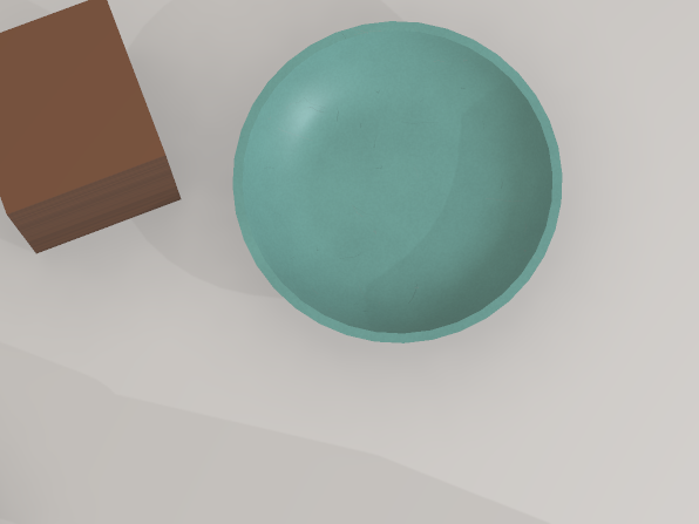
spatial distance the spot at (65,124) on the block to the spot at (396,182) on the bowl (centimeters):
11
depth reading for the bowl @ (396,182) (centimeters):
69
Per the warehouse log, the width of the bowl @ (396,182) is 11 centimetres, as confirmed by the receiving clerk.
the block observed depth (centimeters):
69
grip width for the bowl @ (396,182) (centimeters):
11
